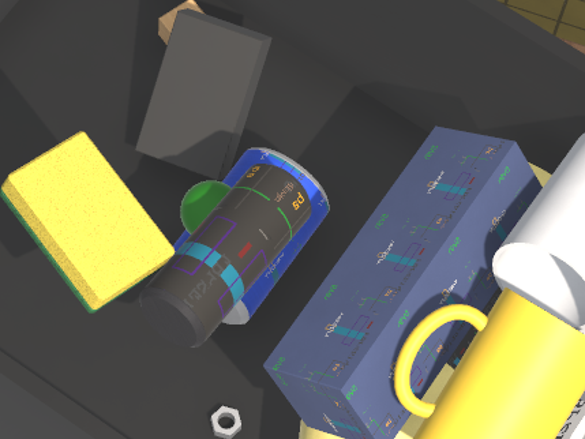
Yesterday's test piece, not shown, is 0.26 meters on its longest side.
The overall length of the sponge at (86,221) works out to 0.11 meters.
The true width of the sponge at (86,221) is 0.07 meters.
